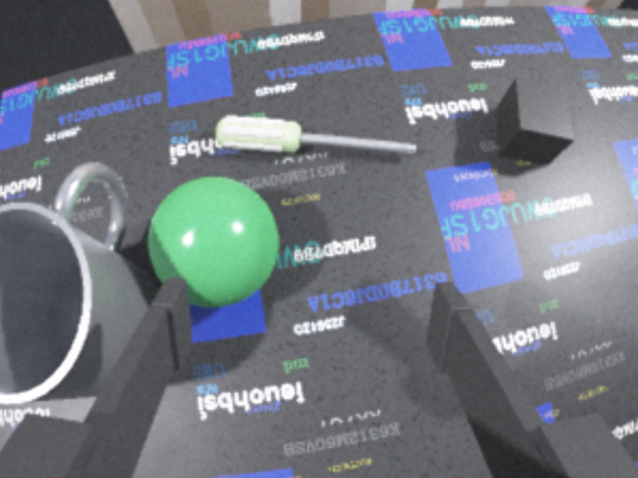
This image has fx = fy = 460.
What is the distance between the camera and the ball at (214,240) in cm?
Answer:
19.7 centimetres
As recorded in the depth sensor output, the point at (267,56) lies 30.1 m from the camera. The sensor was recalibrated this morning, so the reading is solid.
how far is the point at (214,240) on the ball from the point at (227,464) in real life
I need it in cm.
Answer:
12.9 centimetres
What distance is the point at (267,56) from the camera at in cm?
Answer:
I think there's been a mix-up: it looks like 30.1 centimetres, not 30.1 m.
